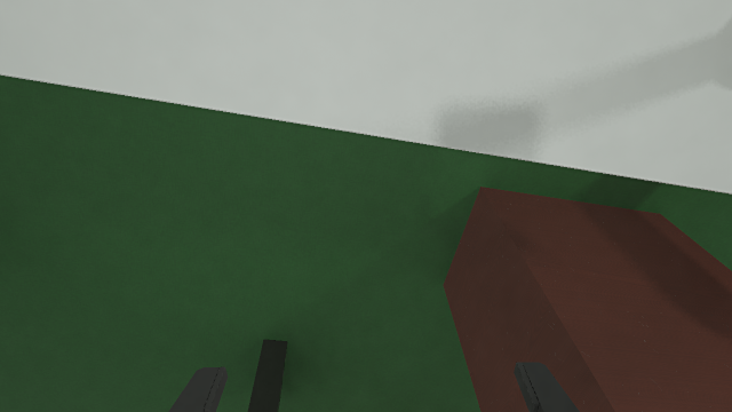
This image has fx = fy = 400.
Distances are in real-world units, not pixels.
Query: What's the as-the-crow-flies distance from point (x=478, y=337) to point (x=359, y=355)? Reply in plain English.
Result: Measured in 3D, the distance from point (x=478, y=337) to point (x=359, y=355) is 79.3cm.
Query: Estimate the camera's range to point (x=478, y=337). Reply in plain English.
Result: The camera is separated from point (x=478, y=337) by 130.8cm.
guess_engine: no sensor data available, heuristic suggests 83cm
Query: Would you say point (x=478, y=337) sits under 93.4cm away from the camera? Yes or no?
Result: no
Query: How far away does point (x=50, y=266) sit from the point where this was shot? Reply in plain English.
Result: Relative to the camera, point (x=50, y=266) sits at a depth of 156.8cm.
